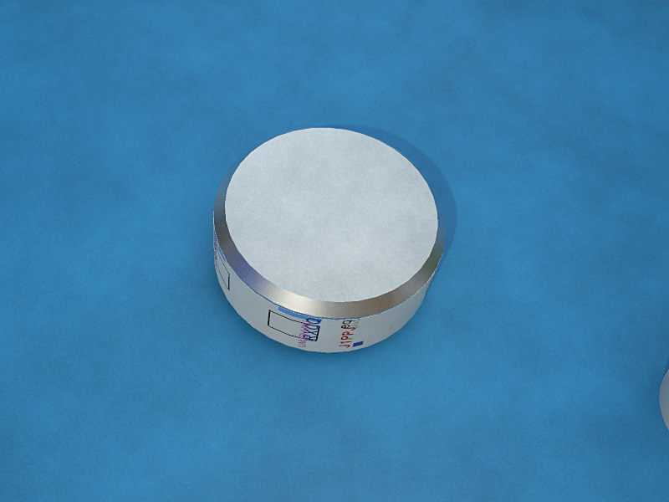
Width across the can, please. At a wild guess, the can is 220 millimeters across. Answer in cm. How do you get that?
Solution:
Depth ≈ 27.5 cm
Edge pixels: (214, 240), (444, 240)
Span in the image = 444 - 214 = 230 px
Focal length ≈ 780 px
True span = depth · span in the image / focal length = 27.5 · 230 / 780 = 8.1 cm
